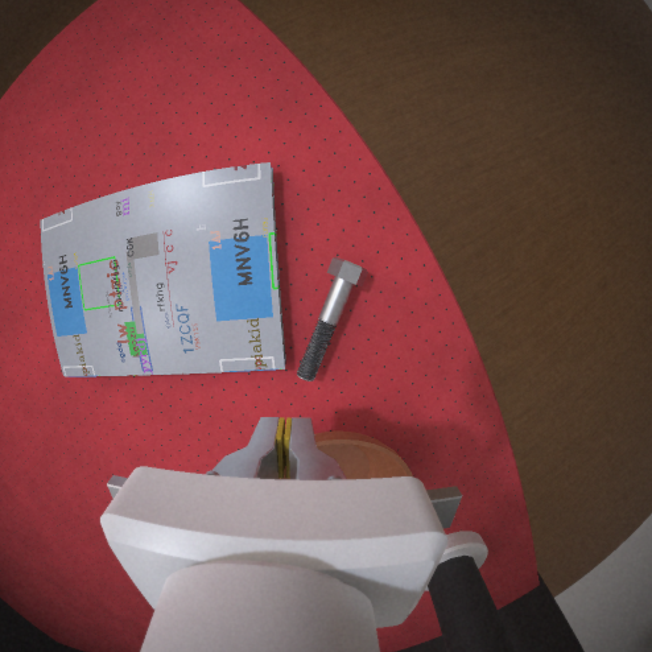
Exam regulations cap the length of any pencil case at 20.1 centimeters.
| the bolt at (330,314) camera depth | 17 centimeters |
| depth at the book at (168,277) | 16.4 centimeters |
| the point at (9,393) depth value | 18.4 centimeters |
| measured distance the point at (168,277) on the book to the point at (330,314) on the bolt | 9.8 centimeters |
